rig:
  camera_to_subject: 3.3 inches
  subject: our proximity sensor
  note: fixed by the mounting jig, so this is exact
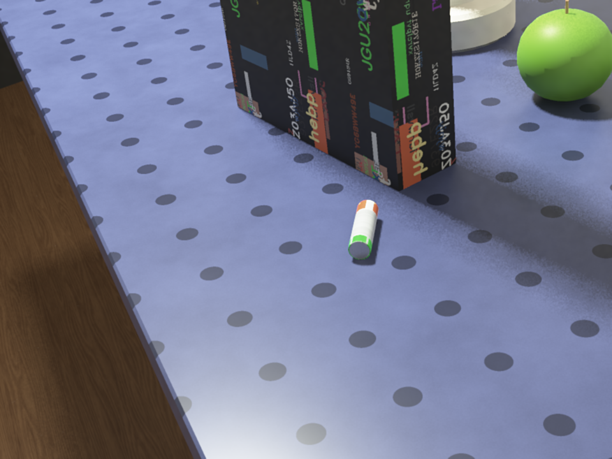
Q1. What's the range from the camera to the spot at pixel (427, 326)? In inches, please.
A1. About 21.8 inches.

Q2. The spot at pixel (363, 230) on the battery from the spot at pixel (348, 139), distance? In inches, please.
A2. About 4.3 inches.

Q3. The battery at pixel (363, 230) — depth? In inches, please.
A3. About 24.4 inches.

